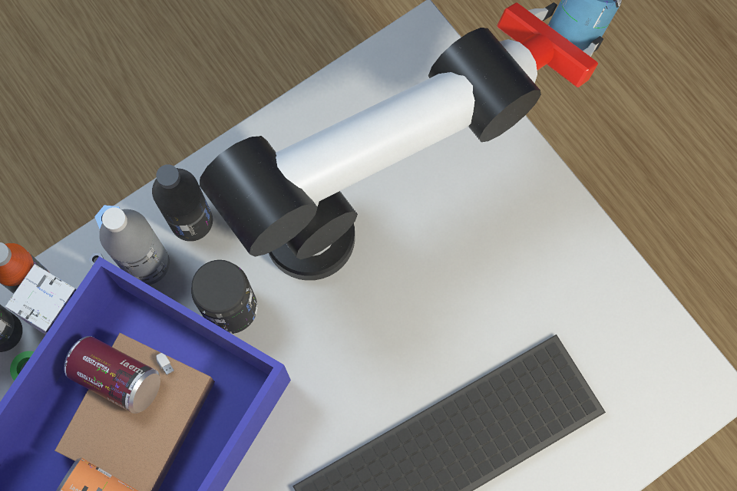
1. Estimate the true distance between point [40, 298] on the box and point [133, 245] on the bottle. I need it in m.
~0.16 meters
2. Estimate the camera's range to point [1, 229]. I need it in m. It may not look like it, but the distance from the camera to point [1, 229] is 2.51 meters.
2.51 meters
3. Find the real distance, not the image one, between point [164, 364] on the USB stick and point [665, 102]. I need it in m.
~1.47 meters
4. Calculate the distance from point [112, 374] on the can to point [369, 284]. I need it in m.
~0.39 meters
